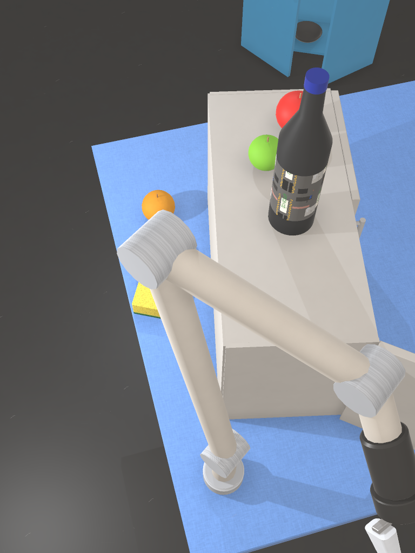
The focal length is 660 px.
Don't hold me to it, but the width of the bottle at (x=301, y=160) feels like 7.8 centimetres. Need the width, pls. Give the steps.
Depth ≈ 92.2 cm
Edge pixels: (277, 145), (328, 157)
Size in pixels = √((328 − 277)² + (157 − 145)²) = 52 px
Real size = depth × size in pixels ÷ focal length = 92.2 × 52 ÷ 660 = 7.3 cm
